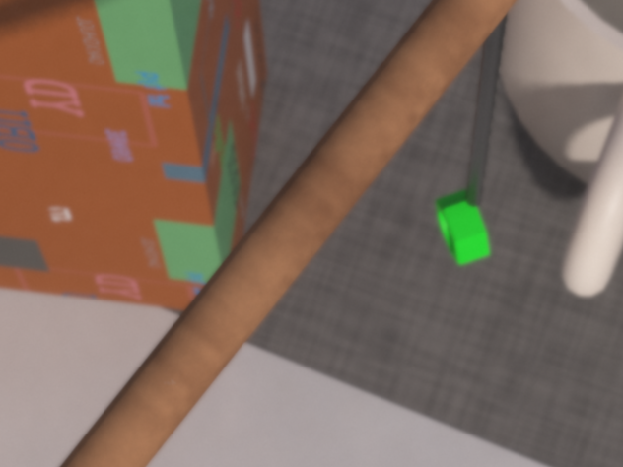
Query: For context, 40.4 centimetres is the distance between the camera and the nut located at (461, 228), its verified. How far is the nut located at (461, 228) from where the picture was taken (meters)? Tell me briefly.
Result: 0.404 m from the camera.
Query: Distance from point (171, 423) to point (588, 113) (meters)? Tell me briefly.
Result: It comes to 0.267 m.
